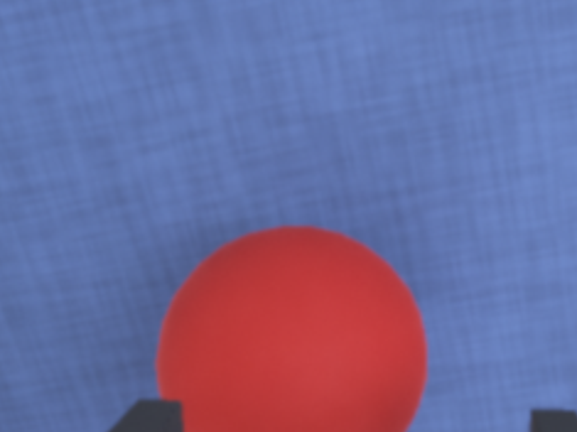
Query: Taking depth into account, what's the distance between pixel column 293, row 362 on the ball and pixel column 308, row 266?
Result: It's about 22 millimeters.
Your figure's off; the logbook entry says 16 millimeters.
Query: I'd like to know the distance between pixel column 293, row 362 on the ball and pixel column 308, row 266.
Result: It comes to 16 millimeters.
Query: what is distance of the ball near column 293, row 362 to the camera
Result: It's 102 millimeters away.
